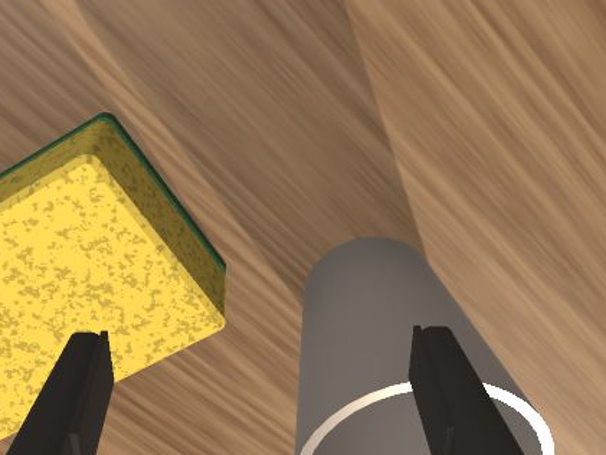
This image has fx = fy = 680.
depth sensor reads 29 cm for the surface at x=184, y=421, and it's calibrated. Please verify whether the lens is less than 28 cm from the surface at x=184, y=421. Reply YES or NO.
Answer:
NO
